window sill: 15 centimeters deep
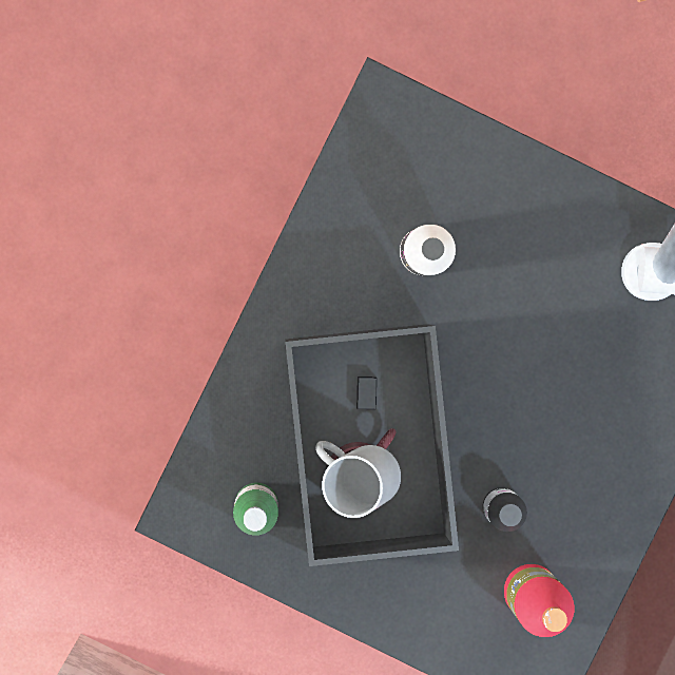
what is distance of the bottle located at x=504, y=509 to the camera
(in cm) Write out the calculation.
Physical size ≈ 5.1 cm
Edge pixels: (491, 523), (518, 496)
Size in pixels = √((518 - 491)² + (523 - 496)²) = 38 px
Focal length ≈ 2450 px
Distance from the camera = focal length × physical size / size in pixels = 2450 × 5.1 / 38 = 328.8 cm
